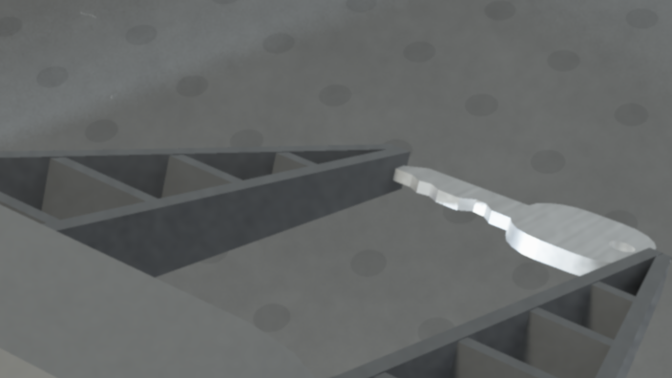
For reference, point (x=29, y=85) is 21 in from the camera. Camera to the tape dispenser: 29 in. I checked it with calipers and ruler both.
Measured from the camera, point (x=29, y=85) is 21 in away.
